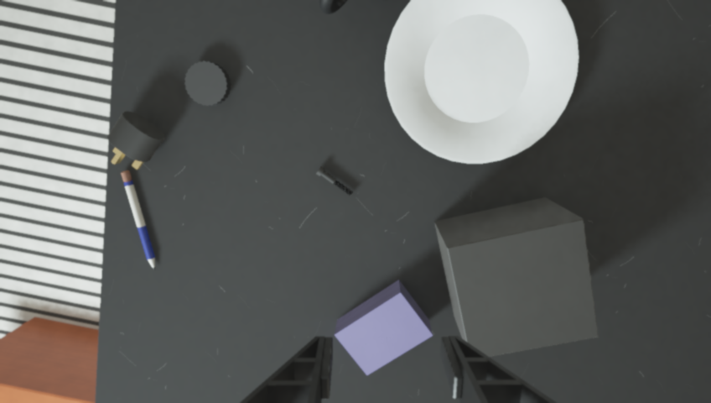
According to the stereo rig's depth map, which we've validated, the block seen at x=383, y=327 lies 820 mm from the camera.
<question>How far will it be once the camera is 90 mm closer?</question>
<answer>Going by the figure you gave, it's 730 mm.</answer>
